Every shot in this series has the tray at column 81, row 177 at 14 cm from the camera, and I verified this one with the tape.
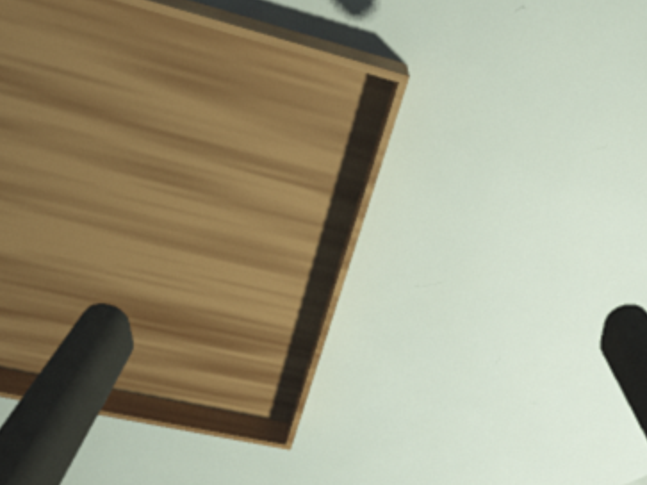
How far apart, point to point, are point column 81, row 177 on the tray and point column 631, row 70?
I get 12.2 cm.
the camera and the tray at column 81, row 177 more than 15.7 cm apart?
no
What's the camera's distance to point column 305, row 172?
13.5 cm.
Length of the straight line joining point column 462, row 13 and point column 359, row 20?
Straight line: 2.1 cm.
